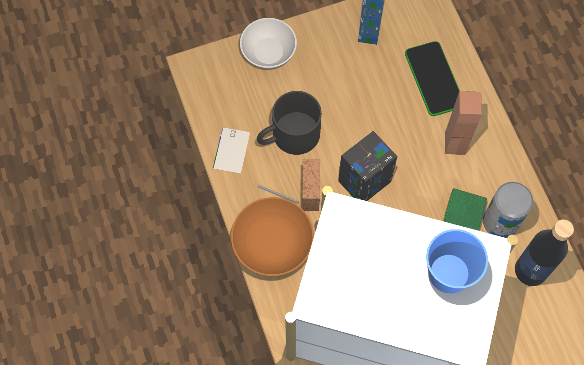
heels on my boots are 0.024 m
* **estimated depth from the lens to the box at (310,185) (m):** 1.8
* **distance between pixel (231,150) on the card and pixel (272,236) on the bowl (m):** 0.2
